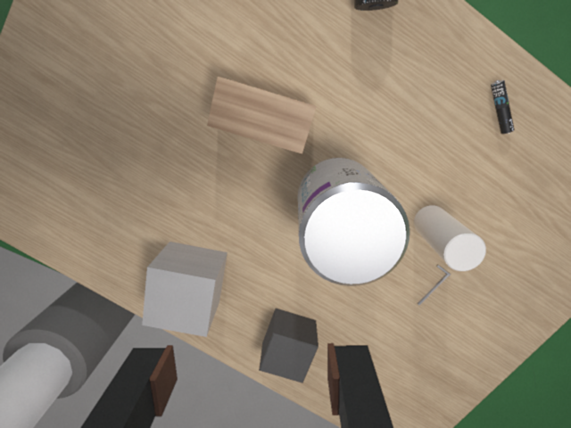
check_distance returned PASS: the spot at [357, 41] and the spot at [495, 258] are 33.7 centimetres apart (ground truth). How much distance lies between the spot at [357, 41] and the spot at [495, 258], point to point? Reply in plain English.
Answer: The stated value is 33.7 centimetres.
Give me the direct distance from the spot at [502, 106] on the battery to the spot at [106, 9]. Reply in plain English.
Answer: Straight line: 46.8 centimetres.
